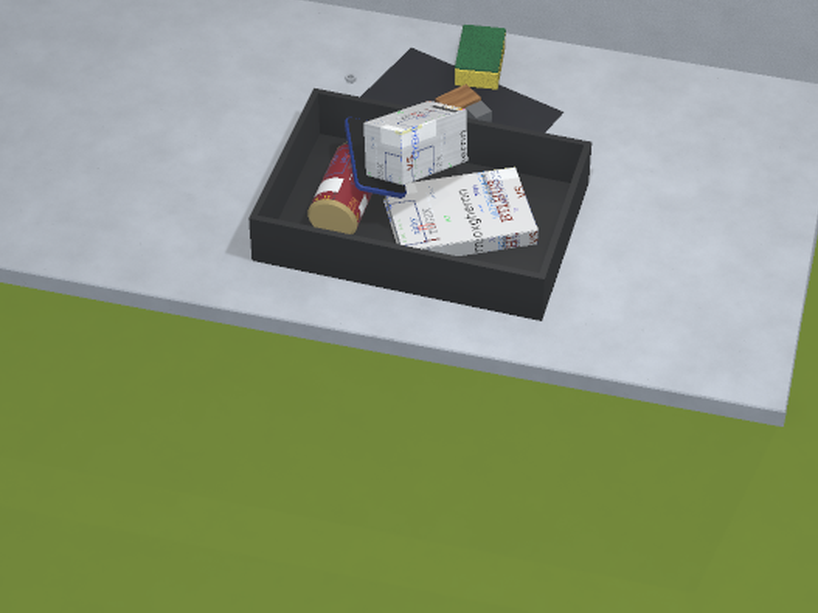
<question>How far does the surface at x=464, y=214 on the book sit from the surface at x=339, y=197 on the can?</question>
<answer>~0.17 m</answer>
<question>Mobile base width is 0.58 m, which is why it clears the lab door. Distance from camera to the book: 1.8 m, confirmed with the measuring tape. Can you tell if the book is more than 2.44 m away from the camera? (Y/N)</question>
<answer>N</answer>
